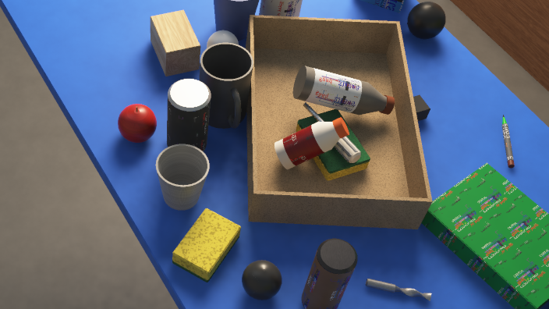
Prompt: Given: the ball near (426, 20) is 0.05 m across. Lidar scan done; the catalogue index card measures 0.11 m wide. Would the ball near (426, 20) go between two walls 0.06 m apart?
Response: yep

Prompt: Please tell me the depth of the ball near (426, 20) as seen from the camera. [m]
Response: about 1.06 m

